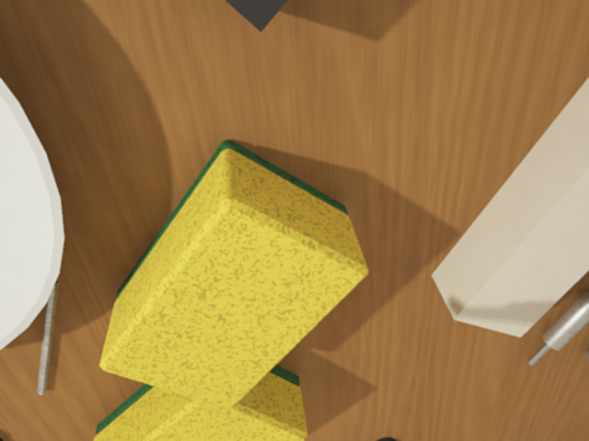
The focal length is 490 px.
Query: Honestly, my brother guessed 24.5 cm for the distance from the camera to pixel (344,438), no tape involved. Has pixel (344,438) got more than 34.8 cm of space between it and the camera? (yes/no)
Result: No
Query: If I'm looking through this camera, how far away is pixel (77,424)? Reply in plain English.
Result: Maybe 26.1 cm.
